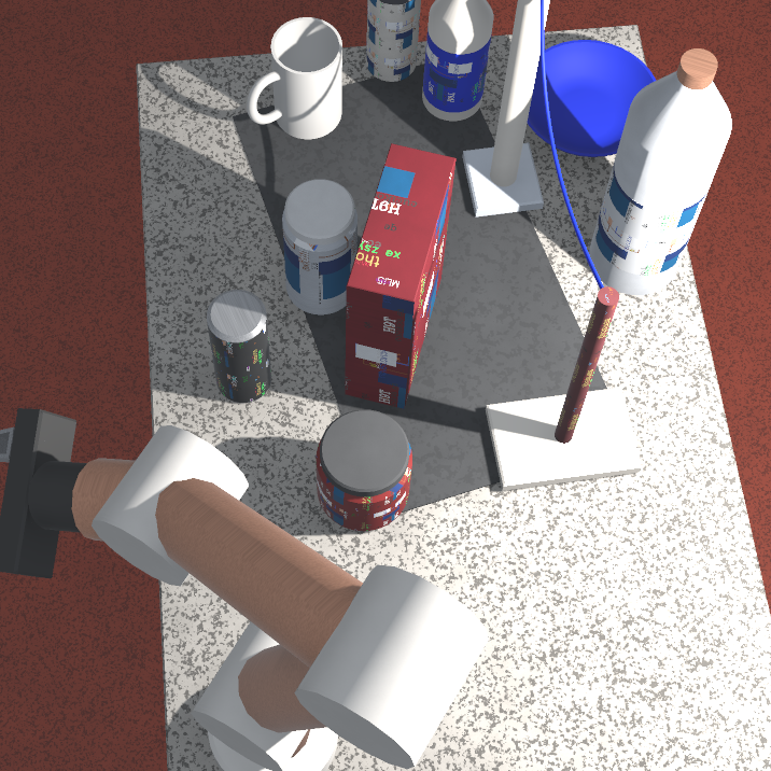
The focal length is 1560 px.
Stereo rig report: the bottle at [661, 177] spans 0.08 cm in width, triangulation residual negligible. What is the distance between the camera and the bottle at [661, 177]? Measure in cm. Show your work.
0.08 cm can't be right, so I'll go by the picture.
True span ≈ 8.5 cm
Edges: (616, 155), (709, 186)
Span in the image = sqrt((709 - 616)^2 + (186 - 155)^2) = 98 px
Distance from the camera = focal length * true span / span in the image = 1560 * 8.5 / 98 = 135.3 cm
